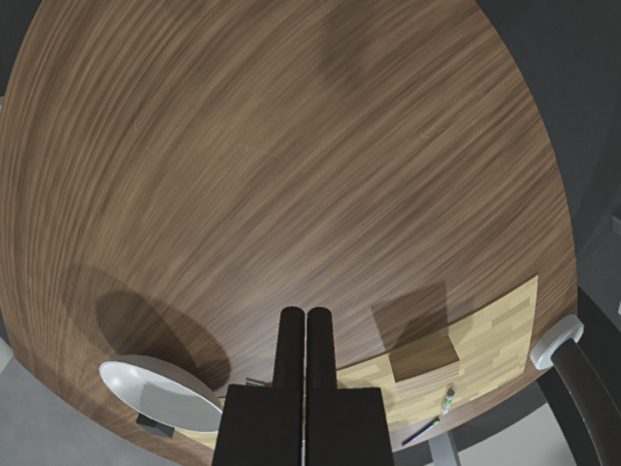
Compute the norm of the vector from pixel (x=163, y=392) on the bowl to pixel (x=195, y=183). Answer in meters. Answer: Somewhere around 0.286 m.
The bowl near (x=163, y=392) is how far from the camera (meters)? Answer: Roughly 0.262 m.
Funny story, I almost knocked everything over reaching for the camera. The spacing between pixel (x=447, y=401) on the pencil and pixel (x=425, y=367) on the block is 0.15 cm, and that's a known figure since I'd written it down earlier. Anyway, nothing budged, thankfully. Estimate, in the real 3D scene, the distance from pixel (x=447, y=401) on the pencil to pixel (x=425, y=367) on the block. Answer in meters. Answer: It looks closer to 0.148 m, so I'd double-check that 0.15 cm.
